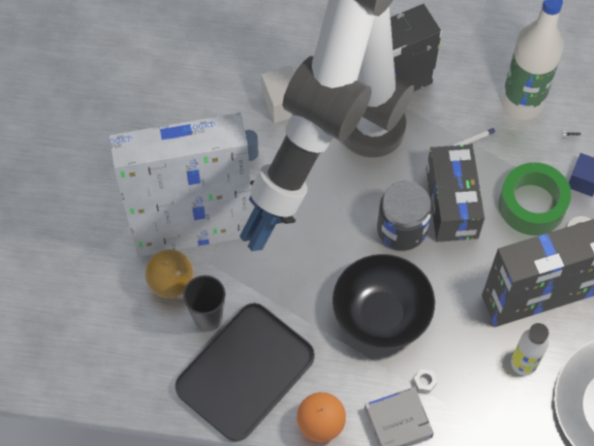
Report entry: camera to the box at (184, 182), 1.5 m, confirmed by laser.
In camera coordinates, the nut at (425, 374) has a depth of 1.6 m.
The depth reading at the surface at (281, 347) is 1.6 m.
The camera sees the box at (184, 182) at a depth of 1.5 m.
